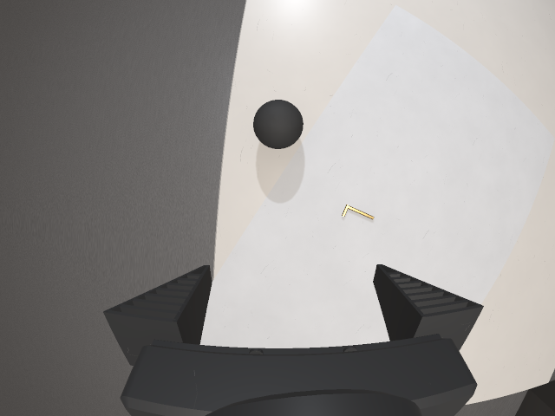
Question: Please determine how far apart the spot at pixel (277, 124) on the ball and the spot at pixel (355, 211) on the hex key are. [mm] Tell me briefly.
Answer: approx 141 mm

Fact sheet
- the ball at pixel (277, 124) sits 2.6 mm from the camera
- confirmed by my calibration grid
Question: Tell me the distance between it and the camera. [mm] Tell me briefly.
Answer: That 2.6 mm doesn't fit this picture. I'd estimate 287 mm.

